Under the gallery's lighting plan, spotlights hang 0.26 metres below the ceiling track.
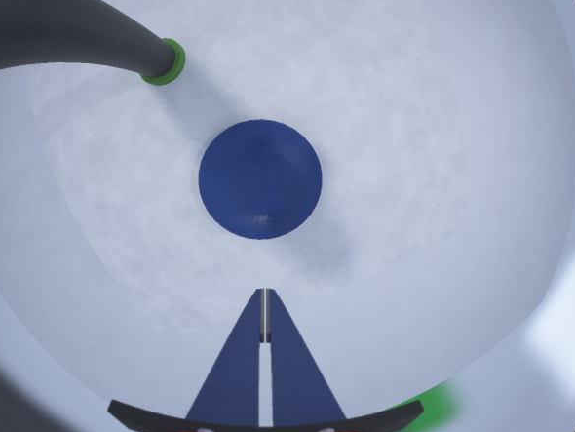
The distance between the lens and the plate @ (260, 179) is 0.408 metres.
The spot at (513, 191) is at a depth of 1.327 metres.
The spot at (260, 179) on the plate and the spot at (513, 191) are 2.242 metres apart.
